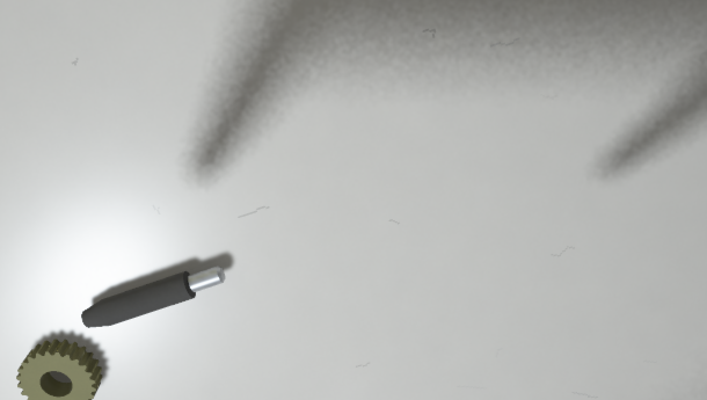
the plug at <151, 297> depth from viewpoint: 0.16 m.
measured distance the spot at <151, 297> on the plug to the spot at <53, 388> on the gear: 0.05 m.
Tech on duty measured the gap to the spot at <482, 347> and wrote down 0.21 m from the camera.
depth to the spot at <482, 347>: 0.21 m.
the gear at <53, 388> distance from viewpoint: 0.19 m.
